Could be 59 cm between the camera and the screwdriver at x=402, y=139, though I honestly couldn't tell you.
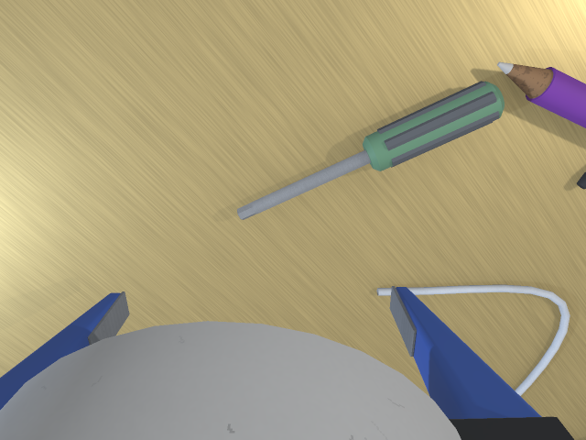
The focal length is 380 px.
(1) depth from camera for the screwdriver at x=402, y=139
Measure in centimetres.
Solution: About 20.2 cm
